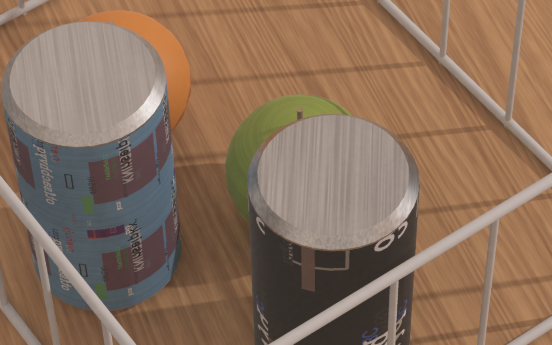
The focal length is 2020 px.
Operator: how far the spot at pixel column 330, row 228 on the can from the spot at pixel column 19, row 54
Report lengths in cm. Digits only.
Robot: 15.2
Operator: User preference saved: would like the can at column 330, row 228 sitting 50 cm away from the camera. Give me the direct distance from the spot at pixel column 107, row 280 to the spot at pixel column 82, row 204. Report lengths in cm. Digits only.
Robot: 5.4
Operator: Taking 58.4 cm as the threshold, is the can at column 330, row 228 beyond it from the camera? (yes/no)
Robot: Yes.
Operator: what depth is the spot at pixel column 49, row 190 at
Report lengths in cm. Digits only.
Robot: 81.2
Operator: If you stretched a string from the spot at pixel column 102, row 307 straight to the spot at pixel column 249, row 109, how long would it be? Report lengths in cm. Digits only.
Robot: 22.8
